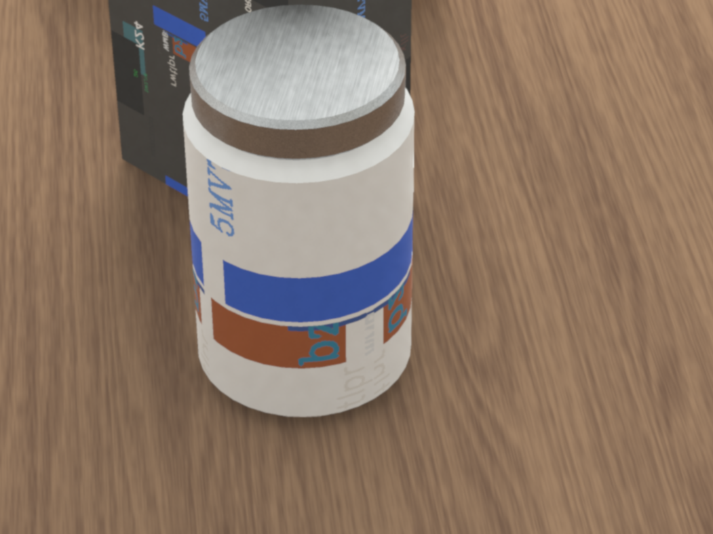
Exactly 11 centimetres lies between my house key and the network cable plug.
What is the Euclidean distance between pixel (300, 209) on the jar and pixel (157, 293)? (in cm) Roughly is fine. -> 13 centimetres
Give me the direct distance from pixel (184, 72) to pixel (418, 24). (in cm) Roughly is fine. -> 16 centimetres
